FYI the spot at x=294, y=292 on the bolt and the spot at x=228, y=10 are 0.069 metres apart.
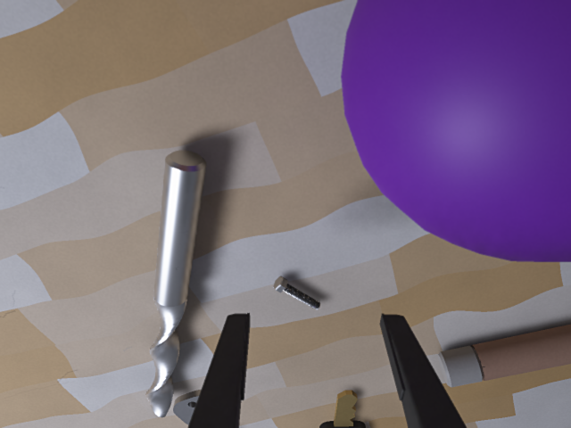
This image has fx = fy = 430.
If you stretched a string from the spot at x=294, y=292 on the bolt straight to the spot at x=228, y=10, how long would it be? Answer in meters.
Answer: 0.069 metres
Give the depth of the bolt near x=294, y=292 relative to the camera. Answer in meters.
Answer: about 0.112 metres
